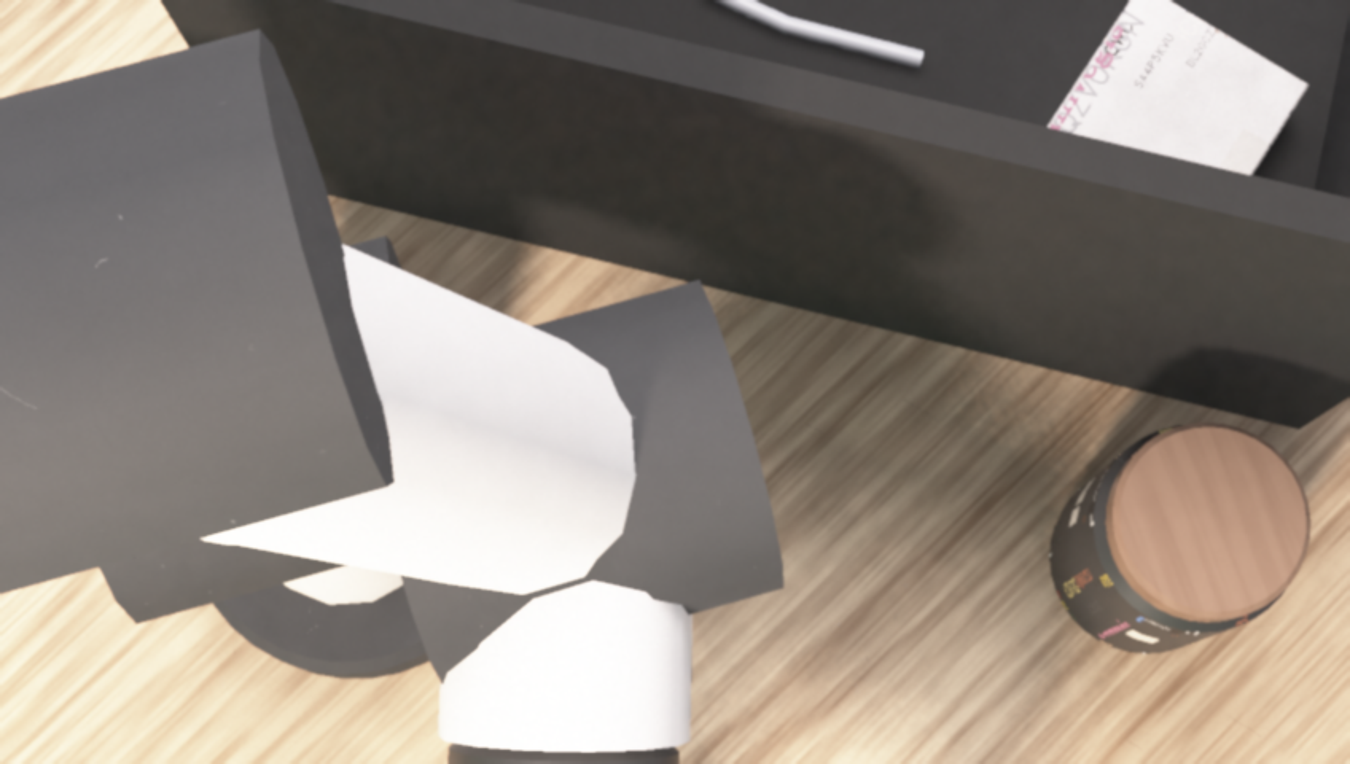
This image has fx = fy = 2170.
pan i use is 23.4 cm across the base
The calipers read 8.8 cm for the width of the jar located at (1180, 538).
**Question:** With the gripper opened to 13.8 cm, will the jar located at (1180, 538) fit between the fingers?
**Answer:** yes

